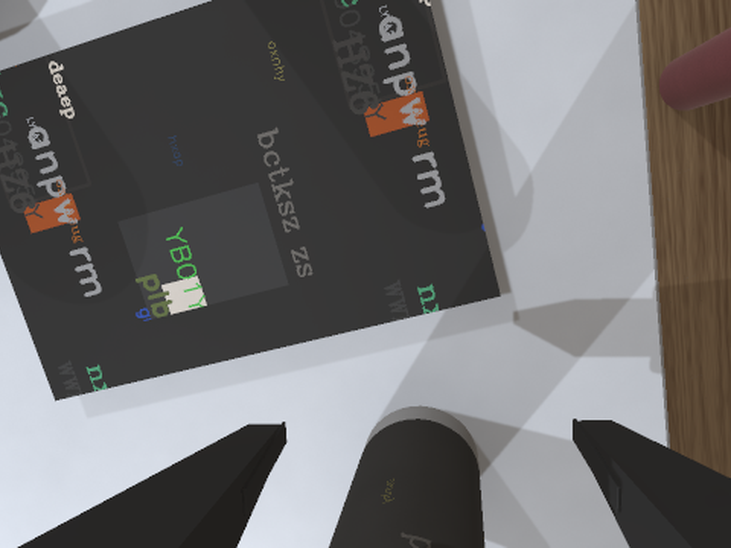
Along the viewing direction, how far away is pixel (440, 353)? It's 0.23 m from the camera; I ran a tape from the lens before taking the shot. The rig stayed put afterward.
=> 0.23 m
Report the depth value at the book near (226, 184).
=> Roughly 0.223 m
